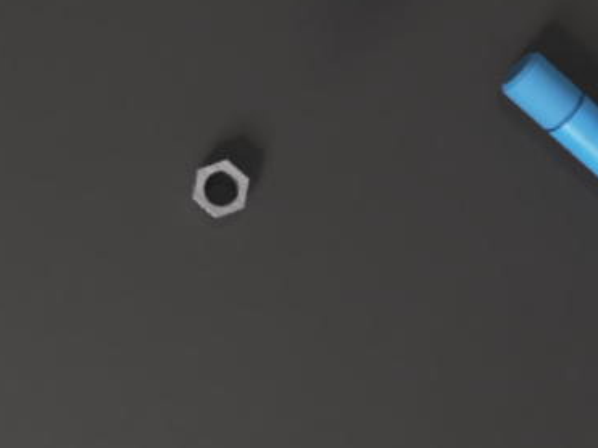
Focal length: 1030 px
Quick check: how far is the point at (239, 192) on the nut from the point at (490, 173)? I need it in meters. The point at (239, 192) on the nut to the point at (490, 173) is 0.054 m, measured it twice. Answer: The stated value is 0.054 m.
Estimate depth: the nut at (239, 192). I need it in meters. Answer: That's 0.202 m.
